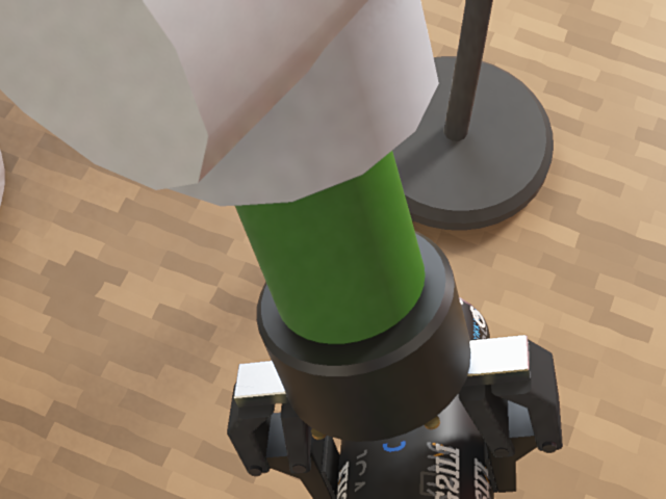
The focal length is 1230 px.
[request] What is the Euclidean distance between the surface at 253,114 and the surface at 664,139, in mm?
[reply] 506
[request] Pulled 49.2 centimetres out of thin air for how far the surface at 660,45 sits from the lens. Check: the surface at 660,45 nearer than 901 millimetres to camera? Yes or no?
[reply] yes
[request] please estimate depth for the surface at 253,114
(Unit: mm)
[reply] 240
